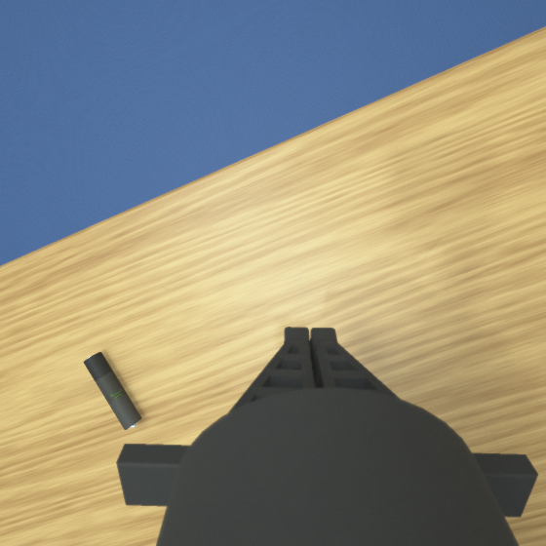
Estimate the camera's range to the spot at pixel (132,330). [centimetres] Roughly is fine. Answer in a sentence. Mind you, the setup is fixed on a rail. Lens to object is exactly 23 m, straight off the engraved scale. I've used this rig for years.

About 23 centimetres, going by the photo. Is 23 m a typo?

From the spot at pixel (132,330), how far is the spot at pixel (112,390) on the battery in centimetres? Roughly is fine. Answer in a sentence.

It comes to 3 centimetres.

